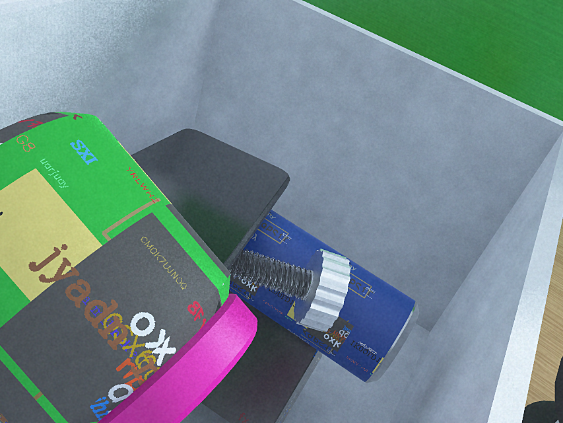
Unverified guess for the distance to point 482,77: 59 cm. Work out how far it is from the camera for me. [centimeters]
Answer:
82
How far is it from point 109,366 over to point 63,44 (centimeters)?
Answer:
25
